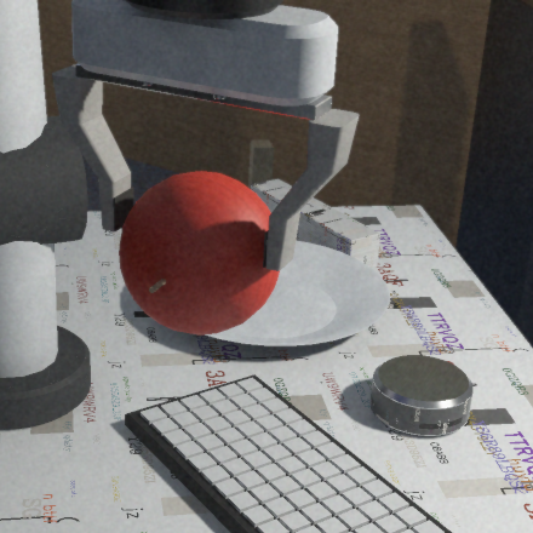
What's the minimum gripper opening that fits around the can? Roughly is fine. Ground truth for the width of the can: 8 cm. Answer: 8 cm
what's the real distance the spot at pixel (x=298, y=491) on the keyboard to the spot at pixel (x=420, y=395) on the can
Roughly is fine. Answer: 15 cm
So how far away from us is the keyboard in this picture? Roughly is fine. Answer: 80 cm
